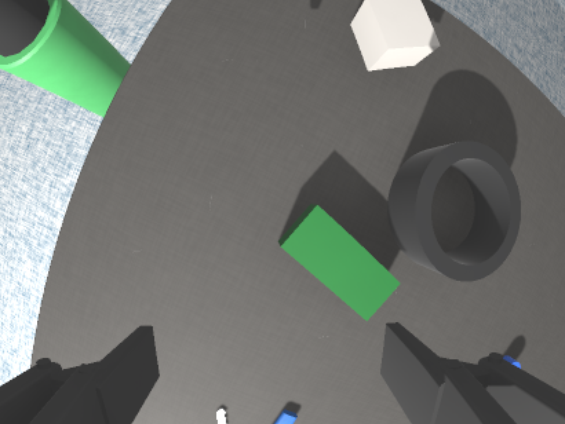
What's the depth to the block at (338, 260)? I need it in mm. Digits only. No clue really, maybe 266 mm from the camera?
220
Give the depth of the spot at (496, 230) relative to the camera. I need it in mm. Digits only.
222
